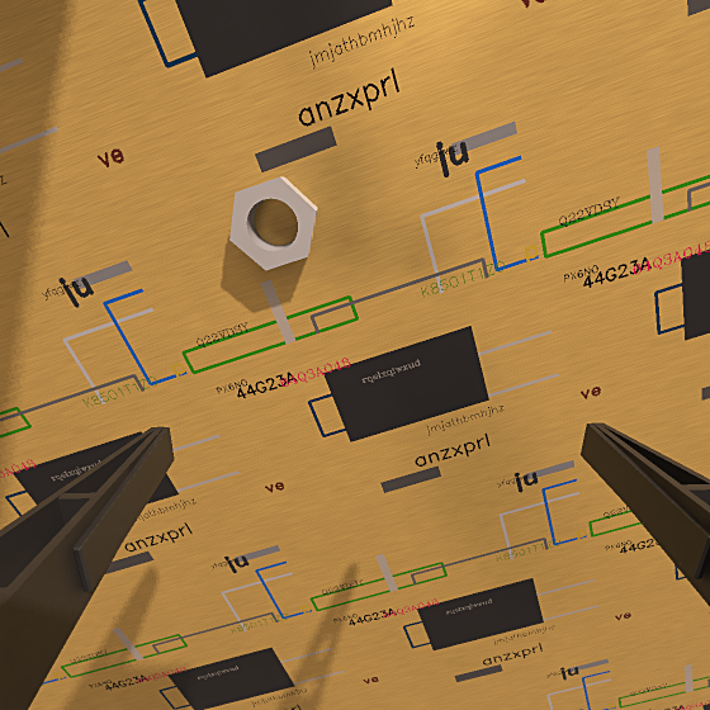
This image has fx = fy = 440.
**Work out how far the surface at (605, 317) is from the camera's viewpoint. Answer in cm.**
21.6 cm

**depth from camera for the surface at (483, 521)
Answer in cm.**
26.1 cm

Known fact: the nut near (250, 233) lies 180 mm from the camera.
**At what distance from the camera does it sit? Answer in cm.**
18 cm

